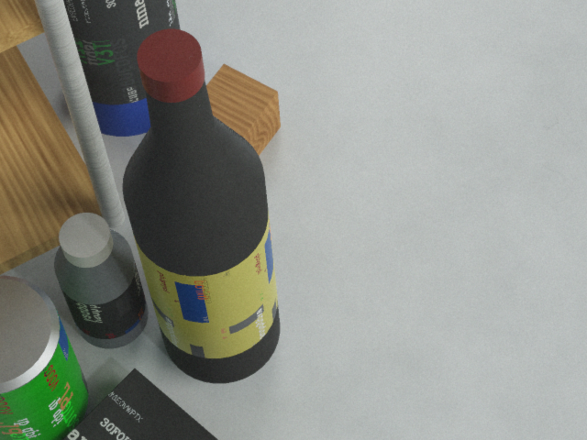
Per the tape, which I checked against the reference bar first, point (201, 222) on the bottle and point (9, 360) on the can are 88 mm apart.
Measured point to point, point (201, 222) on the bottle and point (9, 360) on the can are 88 mm apart.
